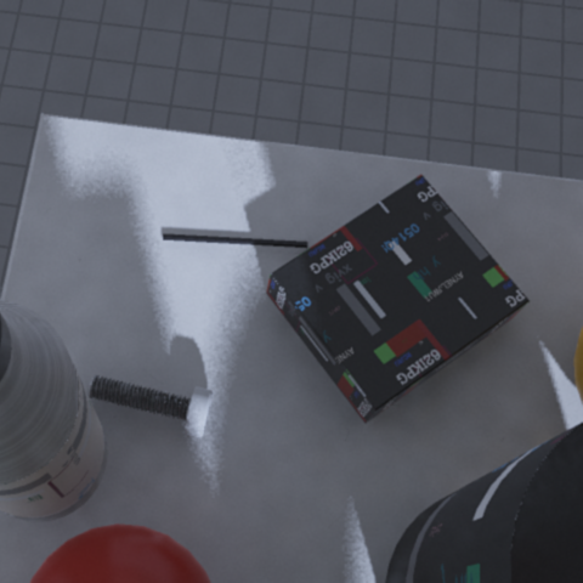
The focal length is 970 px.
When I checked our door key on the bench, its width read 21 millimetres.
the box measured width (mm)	79
